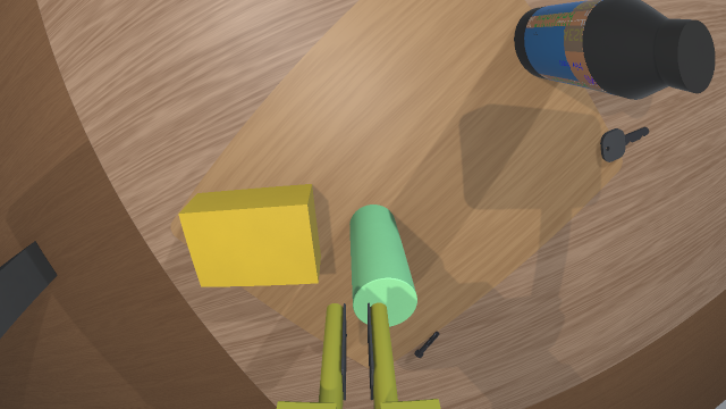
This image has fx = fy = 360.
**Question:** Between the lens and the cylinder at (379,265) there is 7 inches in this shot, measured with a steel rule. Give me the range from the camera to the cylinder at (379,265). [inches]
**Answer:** 7 inches

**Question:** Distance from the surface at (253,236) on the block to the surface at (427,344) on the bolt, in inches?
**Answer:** approx. 7.3 inches

